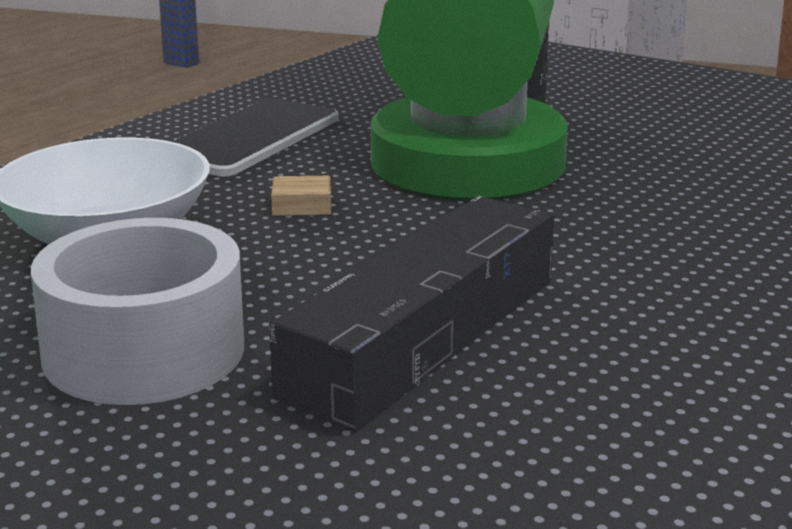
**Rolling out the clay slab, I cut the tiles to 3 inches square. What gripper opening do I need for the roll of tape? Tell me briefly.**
I'd estimate 4 inches.

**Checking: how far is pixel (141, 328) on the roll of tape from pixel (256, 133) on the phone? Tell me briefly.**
Somewhere around 13 inches.

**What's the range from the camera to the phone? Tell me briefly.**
33 inches from the camera.

